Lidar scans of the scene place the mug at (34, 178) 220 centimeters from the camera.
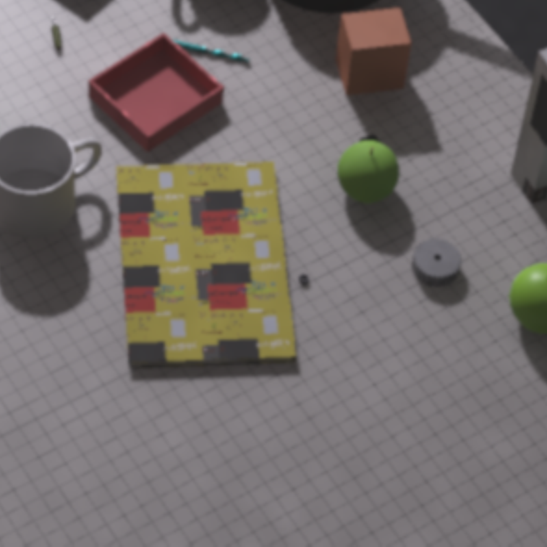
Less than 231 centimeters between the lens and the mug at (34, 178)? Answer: yes
